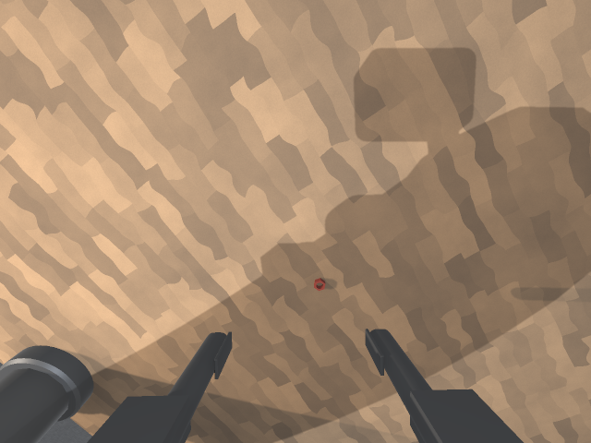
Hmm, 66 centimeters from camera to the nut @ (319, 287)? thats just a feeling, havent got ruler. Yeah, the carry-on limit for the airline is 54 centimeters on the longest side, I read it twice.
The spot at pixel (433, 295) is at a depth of 23 centimeters.
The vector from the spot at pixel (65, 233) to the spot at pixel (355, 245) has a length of 26 centimeters.
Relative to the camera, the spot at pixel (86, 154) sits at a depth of 21 centimeters.
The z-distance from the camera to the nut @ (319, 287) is 23 centimeters.
